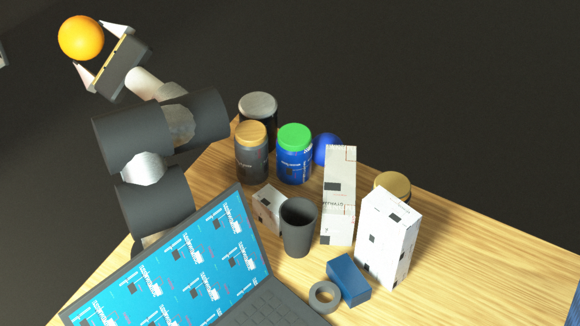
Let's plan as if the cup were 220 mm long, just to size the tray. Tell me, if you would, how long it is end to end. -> 111 mm
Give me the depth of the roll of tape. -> 1119 mm
